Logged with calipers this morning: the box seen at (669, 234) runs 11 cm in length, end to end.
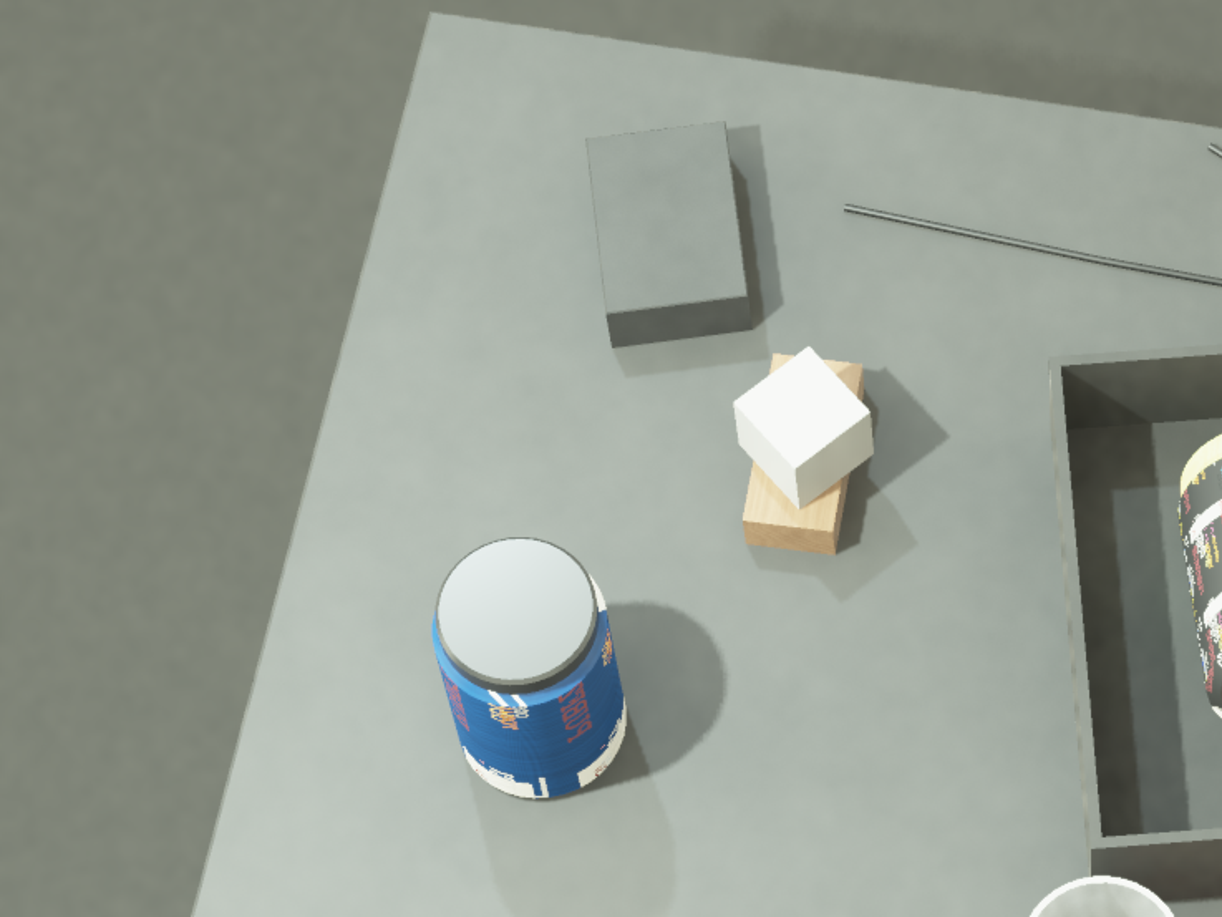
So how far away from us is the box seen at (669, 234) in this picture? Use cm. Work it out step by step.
Physical span = 11.0 cm (from the question)
Edge pixels: (655, 130), (681, 339)
Span in the image = √((681 − 655)² + (339 − 130)²) = 211 px
Focal length ≈ 5320 px
Depth = focal length × physical span / span in the image = 5320 × 11.0 / 211 = 277.3 cm
